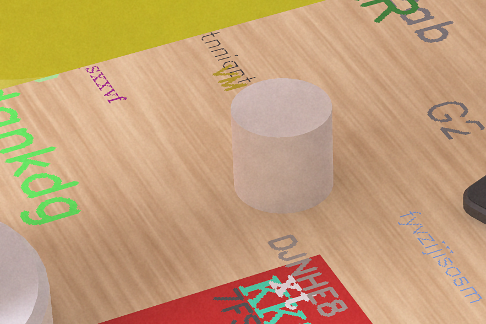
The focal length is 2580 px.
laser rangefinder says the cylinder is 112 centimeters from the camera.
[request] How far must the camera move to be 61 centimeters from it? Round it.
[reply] 51 centimeters.
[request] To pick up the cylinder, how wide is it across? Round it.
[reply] About 4 centimeters.
